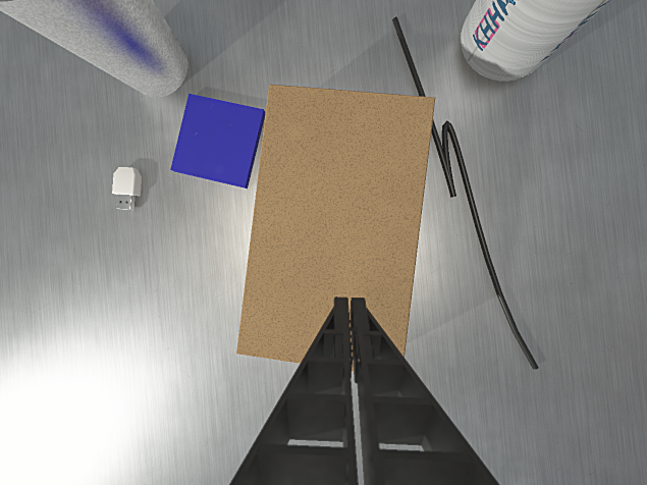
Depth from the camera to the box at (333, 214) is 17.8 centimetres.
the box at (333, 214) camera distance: 17.8 centimetres
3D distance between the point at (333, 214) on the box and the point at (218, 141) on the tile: 11.8 centimetres
